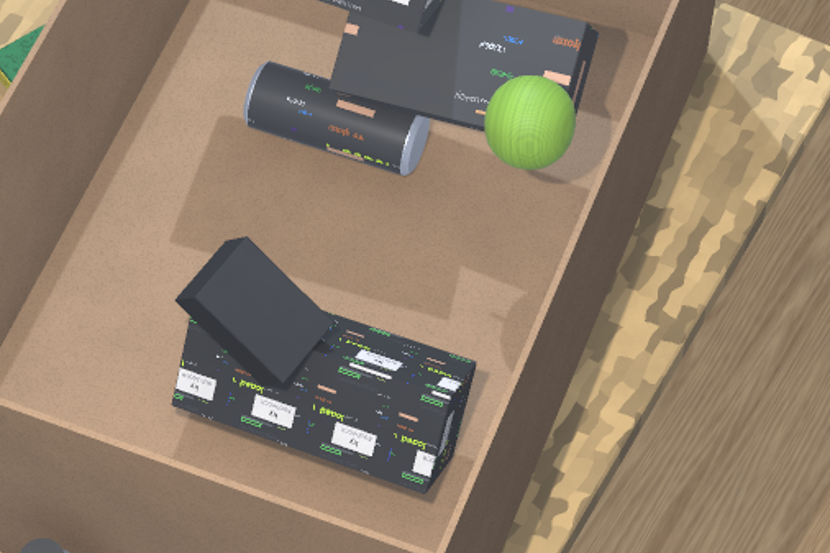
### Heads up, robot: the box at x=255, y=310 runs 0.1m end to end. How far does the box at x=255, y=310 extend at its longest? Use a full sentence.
The overall length of the box at x=255, y=310 works out to 0.1m.

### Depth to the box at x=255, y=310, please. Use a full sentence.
The box at x=255, y=310 has a depth from the camera of 2m.

